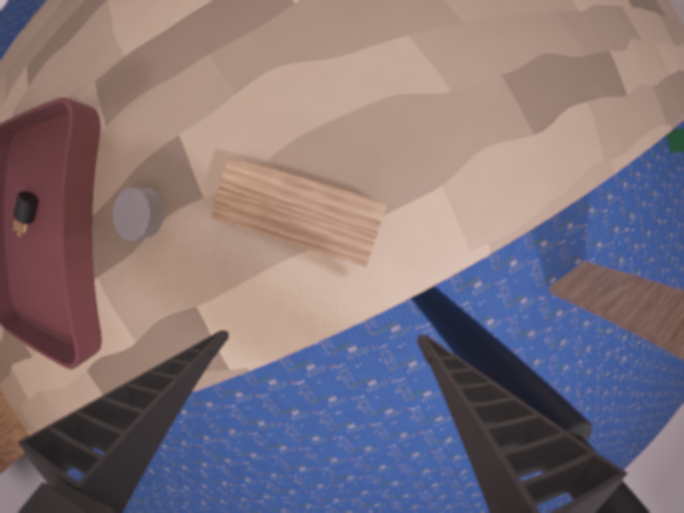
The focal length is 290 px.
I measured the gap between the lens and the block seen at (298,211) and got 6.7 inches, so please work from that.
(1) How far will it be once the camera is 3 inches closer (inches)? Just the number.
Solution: 3.7
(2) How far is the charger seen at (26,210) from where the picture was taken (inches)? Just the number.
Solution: 6.4
